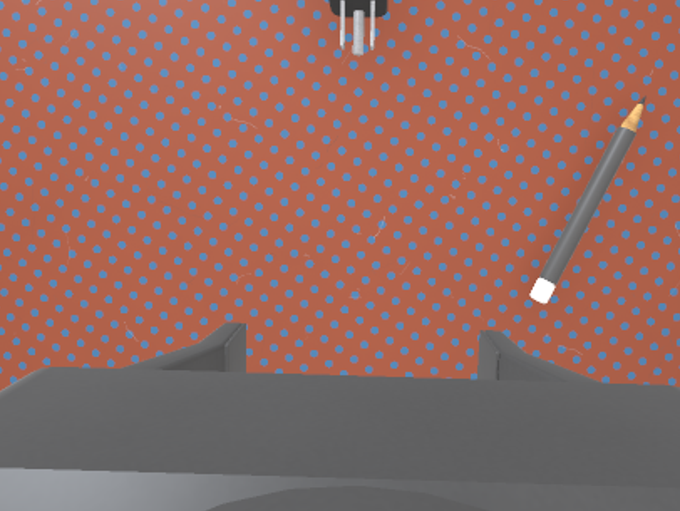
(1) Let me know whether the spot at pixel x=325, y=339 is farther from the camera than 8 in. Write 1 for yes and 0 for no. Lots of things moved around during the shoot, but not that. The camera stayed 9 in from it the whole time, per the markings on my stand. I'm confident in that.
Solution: 1
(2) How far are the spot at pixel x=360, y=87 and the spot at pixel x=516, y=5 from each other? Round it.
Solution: 3 in
